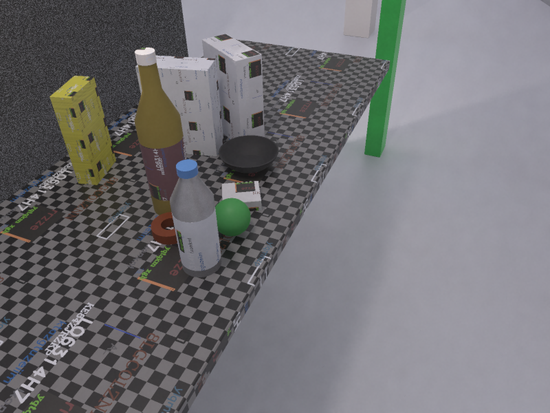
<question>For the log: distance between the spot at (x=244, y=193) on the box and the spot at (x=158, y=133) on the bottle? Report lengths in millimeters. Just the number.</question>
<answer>205</answer>
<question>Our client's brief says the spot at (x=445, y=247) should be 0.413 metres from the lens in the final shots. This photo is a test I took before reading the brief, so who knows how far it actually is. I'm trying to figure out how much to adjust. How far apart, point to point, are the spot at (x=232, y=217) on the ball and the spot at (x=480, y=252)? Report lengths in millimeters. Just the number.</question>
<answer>1276</answer>
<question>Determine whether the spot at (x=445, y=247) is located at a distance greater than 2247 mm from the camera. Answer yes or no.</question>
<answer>no</answer>
